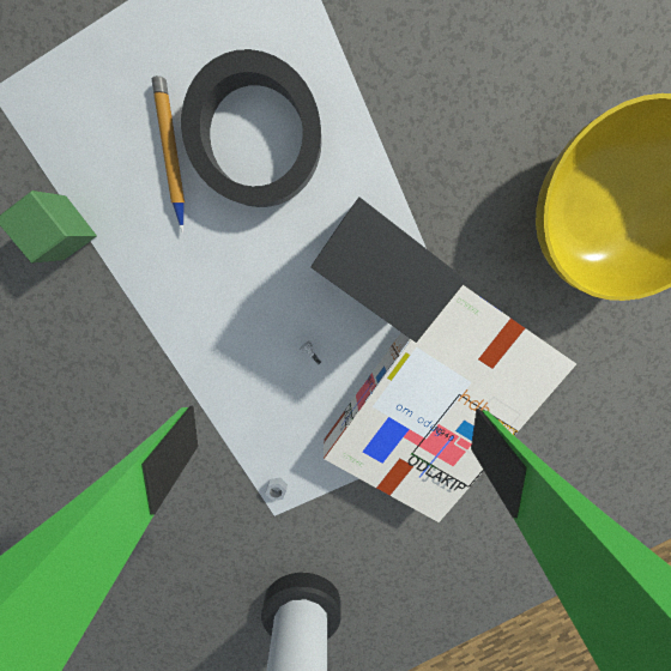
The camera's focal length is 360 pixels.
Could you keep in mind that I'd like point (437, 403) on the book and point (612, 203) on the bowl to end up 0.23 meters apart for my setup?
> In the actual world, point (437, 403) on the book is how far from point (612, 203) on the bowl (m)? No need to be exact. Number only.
0.22
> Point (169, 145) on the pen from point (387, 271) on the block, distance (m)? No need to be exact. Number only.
0.2
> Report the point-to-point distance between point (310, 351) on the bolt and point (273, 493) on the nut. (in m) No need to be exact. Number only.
0.16
